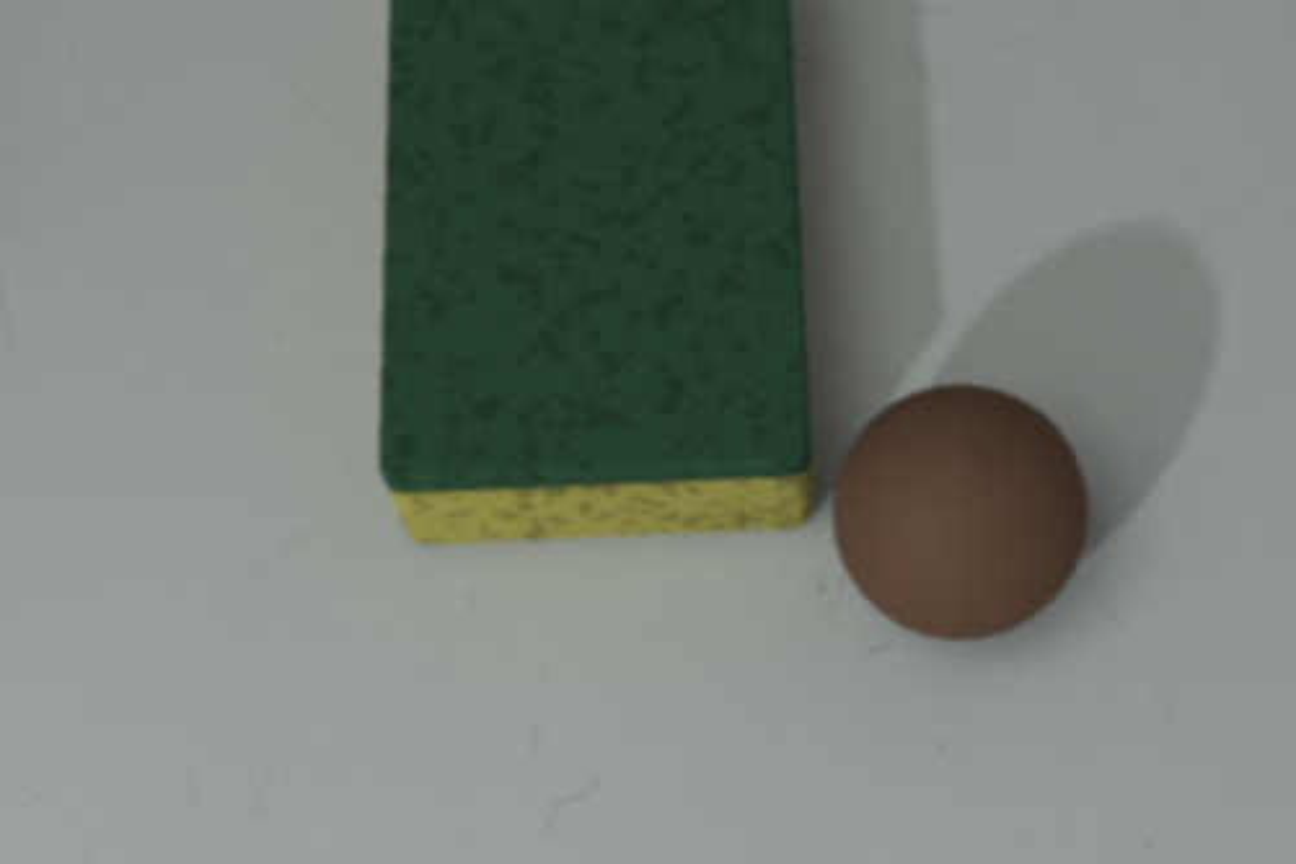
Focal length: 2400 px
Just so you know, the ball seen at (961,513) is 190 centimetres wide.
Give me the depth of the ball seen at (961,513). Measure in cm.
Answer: 35.3 centimetres
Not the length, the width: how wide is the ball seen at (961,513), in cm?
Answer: It looks closer to 3.8 centimetres, so I'd double-check that 190 centimetres.
